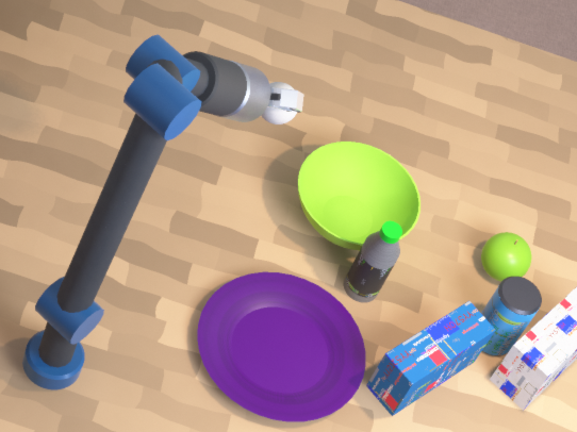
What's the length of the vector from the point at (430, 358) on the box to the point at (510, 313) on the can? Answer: They're about 0.5 ft apart.
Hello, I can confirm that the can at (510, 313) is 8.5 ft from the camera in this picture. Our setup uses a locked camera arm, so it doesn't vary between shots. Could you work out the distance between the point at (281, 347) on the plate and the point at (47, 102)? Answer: It comes to 1.7 ft.
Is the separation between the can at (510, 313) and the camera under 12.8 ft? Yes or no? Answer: yes
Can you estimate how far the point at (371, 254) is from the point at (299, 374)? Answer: Straight line: 0.6 ft.
